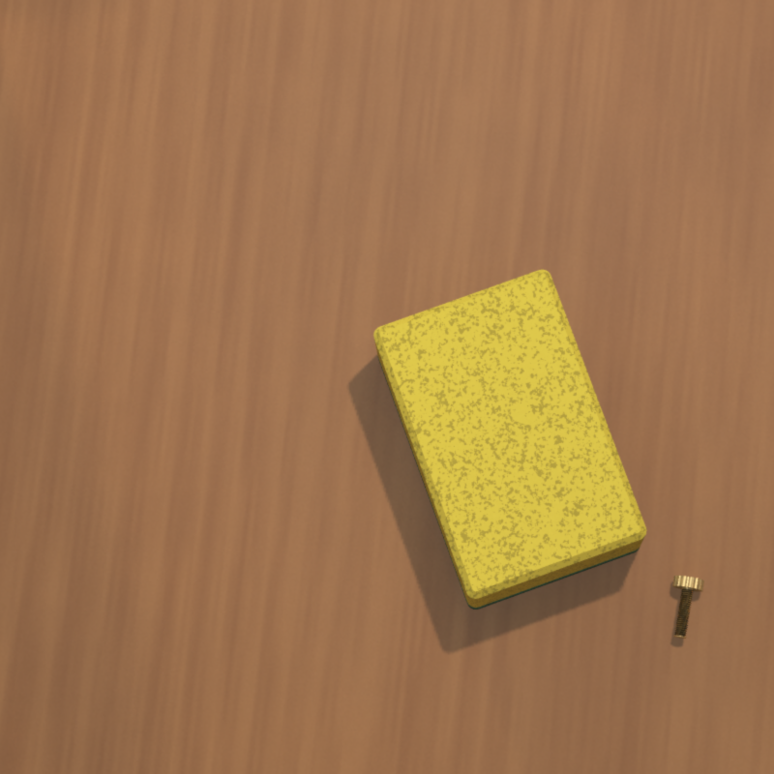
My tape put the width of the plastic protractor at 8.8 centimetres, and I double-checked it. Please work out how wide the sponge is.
5.9 centimetres

